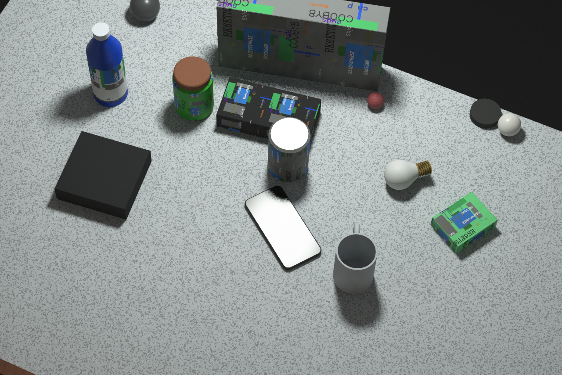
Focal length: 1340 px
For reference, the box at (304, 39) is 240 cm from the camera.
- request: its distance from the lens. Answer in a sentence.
It's 240 cm.
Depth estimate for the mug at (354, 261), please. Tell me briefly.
Depth: 232 cm.
